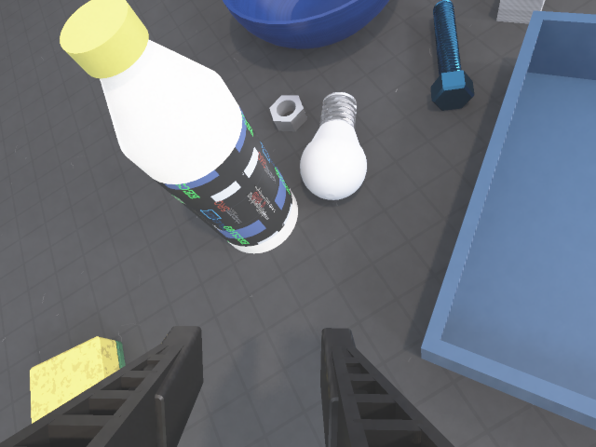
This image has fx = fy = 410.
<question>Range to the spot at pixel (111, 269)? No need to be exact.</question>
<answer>approximately 0.33m</answer>
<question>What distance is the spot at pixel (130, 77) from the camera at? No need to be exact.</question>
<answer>approximately 0.16m</answer>
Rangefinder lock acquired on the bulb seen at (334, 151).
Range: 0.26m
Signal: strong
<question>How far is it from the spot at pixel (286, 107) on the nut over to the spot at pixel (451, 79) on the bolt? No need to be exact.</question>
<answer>approximately 0.13m</answer>
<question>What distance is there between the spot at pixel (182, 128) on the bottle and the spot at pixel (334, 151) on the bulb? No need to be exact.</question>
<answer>approximately 0.11m</answer>
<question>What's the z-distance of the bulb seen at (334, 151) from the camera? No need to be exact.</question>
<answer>0.26m</answer>
